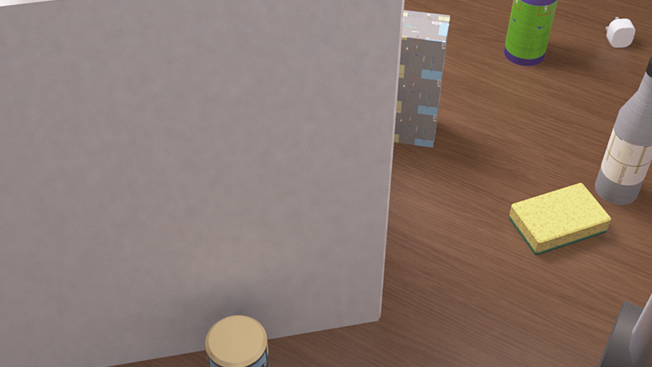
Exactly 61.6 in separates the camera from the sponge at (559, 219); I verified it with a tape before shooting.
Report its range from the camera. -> Seen from the camera, the sponge at (559, 219) lies at a depth of 61.6 in.
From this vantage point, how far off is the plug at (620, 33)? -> The plug at (620, 33) sits 76.7 in from the camera.
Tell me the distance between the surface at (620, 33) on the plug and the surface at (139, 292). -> Measured in 3D, the distance from the surface at (620, 33) on the plug to the surface at (139, 292) is 50.2 in.
